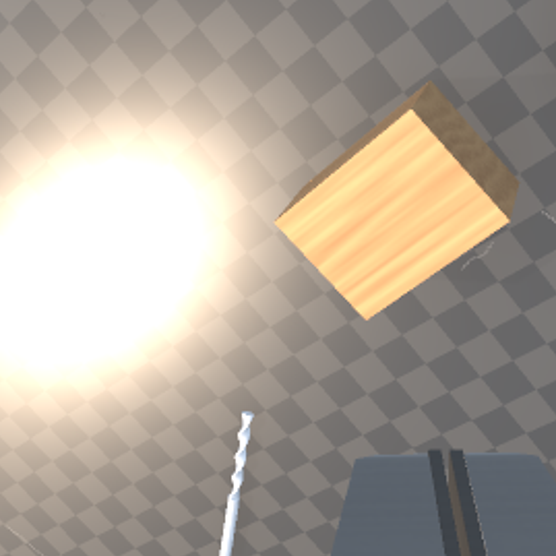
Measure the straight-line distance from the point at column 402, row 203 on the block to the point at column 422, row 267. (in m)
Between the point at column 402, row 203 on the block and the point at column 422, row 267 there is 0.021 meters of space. 0.021 meters
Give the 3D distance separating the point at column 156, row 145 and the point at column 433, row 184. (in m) roughly 0.105 meters
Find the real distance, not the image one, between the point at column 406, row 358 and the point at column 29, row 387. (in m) roughly 0.166 meters
